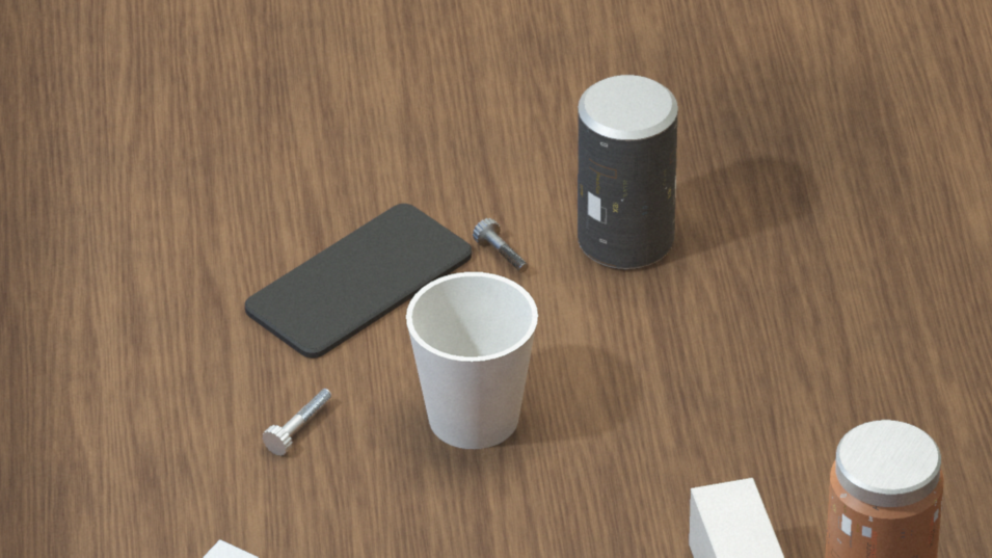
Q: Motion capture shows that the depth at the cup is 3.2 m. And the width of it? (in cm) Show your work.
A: Depth = 320.0 cm (given)
Edge pixels: (416, 360), (529, 360)
Span in the image = 529 - 416 = 113 px
Focal length ~ 4060 px
True span = depth * span in the image / focal length = 320.0 * 113 / 4060 = 8.9 cm
